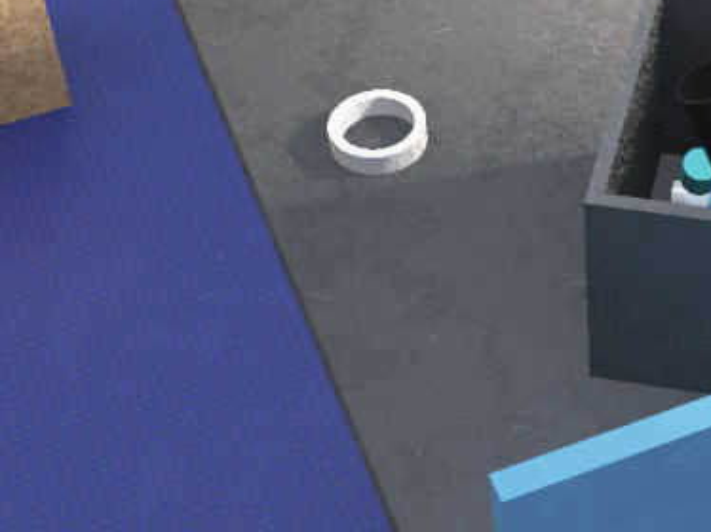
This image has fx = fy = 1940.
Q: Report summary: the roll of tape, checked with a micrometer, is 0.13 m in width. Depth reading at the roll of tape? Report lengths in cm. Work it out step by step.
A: Physical size ≈ 13.0 cm, as given
Opposite edges: (329, 132), (426, 132)
Apparent size = 426 − 329 = 97 px
Distance from the camera = focal length × physical size / apparent size = 1940 × 13.0 / 97 = 260.0 cm
